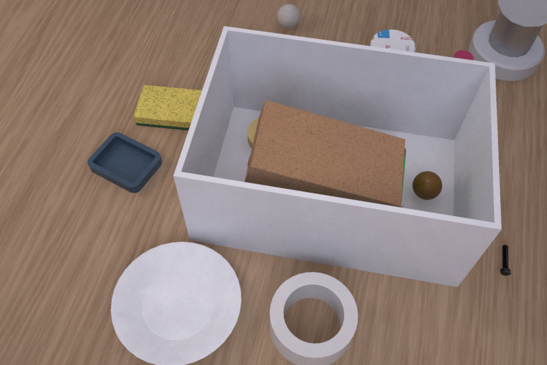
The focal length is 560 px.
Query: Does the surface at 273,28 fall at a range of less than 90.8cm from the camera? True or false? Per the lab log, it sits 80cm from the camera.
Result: True
